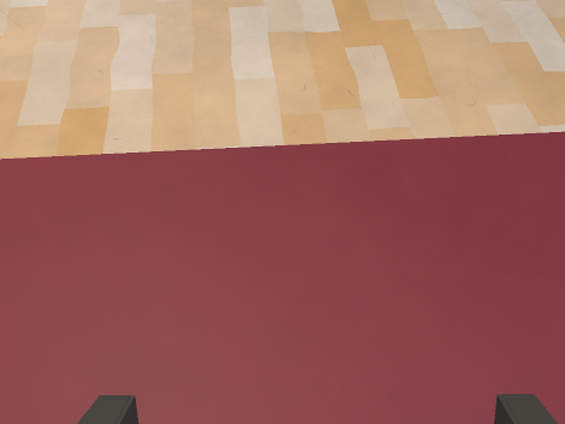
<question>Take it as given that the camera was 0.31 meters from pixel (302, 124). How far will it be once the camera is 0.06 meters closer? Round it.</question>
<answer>0.25 meters</answer>
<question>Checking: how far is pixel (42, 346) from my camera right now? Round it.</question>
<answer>0.22 meters</answer>
